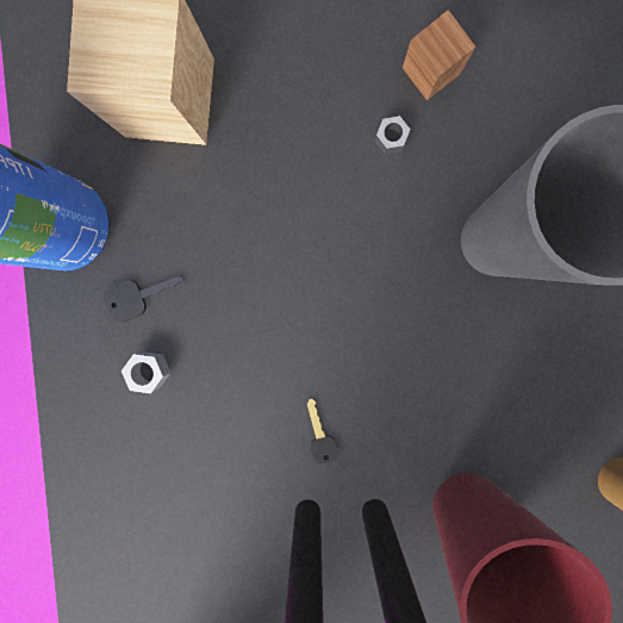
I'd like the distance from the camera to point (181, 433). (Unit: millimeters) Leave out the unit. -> 276
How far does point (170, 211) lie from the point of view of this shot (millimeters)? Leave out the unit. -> 271
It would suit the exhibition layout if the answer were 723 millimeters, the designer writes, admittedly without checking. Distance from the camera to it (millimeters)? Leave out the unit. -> 271
